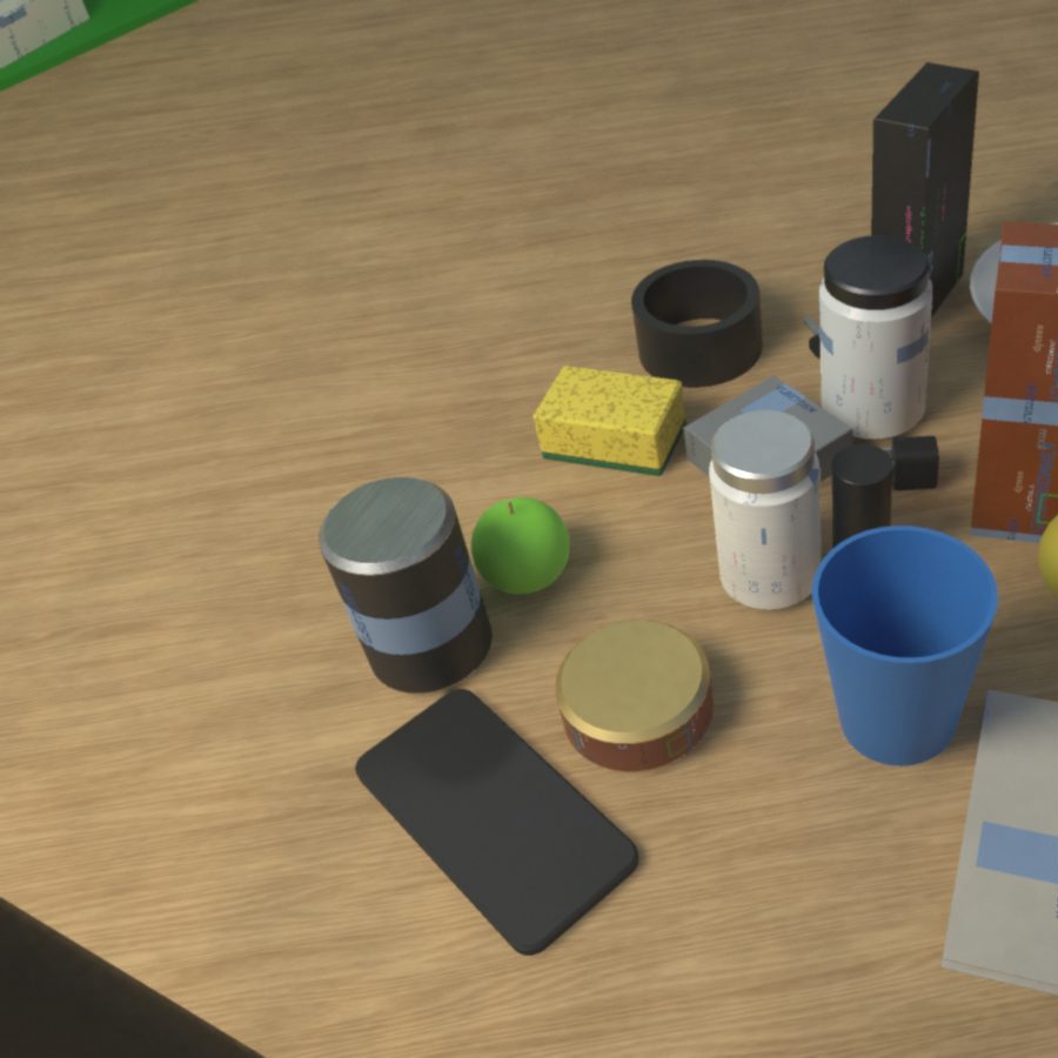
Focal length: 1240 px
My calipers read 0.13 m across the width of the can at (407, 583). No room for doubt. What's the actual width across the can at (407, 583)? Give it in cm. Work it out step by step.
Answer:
Physical size: about 13.0 cm, as given
No estimate is needed, so the answer is 13.0 cm.
